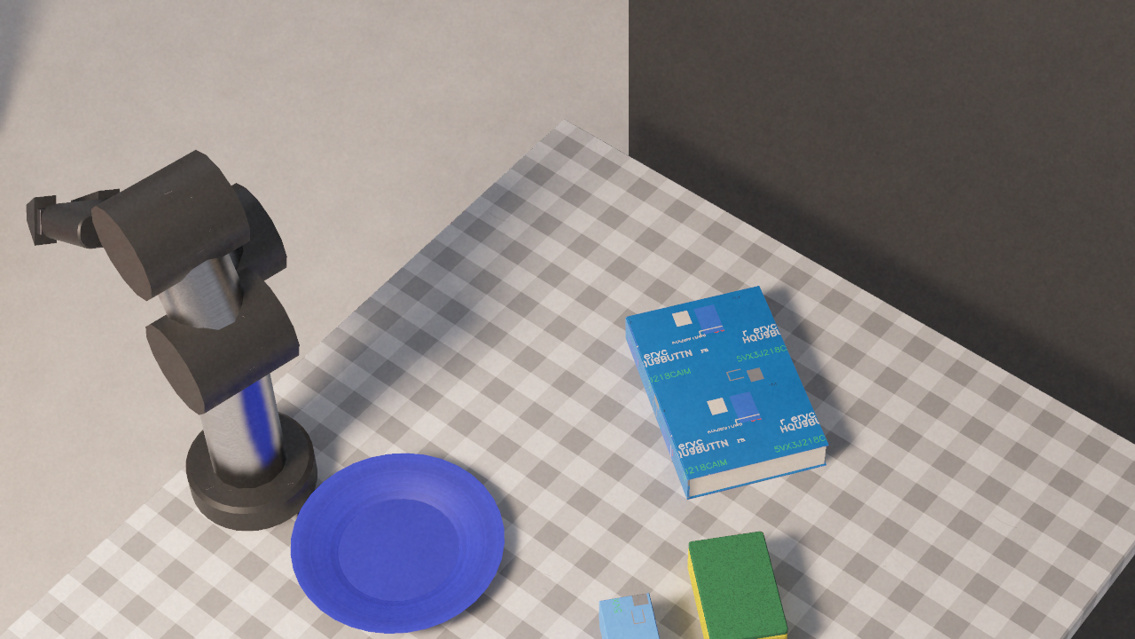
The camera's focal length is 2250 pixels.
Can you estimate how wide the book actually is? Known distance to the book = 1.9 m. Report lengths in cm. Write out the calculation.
Distance from the camera = 190.0 cm (as stated)
Edge pixels: (656, 417), (794, 365)
Apparent size = √((794 - 656)² + (417 - 365)²) = 147 px
Physical size = distance from the camera × apparent size / focal length = 190.0 × 147 / 2250 = 12.4 cm
